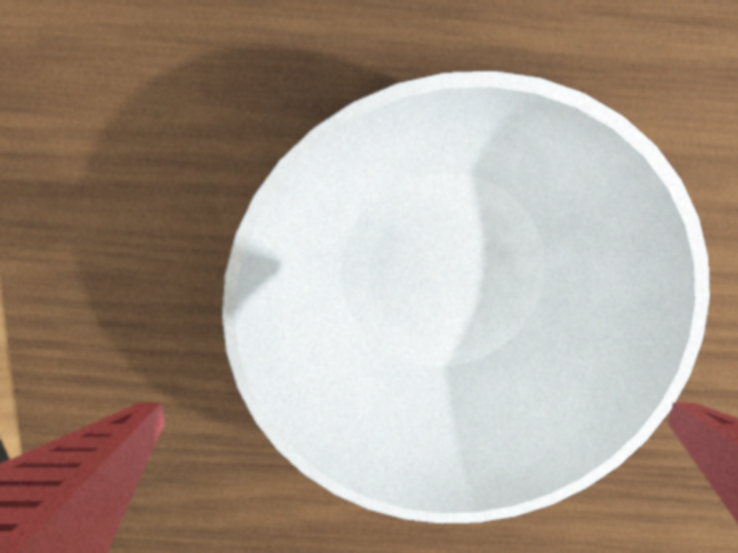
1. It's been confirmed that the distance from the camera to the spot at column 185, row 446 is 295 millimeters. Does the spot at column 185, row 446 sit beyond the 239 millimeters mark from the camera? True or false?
true
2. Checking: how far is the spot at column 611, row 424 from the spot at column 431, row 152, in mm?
I get 127 millimeters.
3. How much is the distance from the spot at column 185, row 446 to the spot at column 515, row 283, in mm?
178 millimeters
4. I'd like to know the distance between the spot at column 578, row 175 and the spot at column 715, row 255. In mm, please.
90 millimeters
